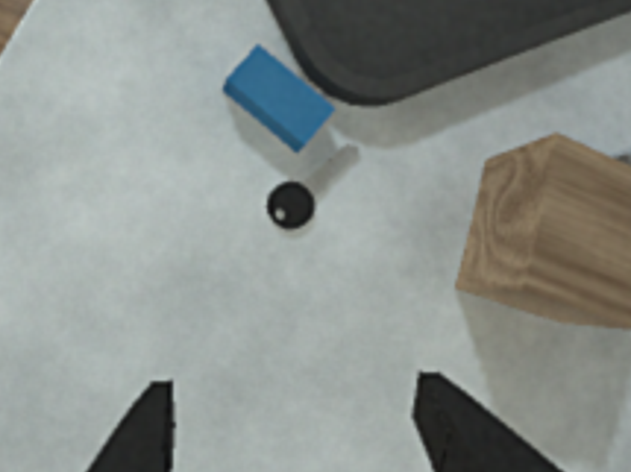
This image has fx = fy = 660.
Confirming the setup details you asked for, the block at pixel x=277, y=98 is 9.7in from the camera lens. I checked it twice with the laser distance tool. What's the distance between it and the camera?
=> 9.7in
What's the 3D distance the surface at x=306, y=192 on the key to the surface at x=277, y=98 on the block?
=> 1.5in
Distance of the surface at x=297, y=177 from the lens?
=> 10.4in
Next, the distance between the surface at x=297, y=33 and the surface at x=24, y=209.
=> 5in
